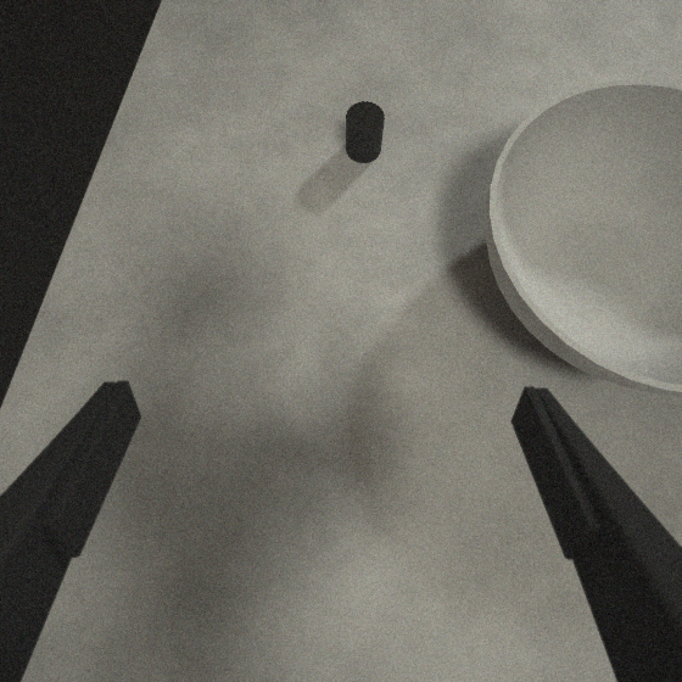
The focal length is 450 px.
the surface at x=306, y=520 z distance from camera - 220 mm
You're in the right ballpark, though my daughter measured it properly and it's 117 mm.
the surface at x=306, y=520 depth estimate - 117 mm
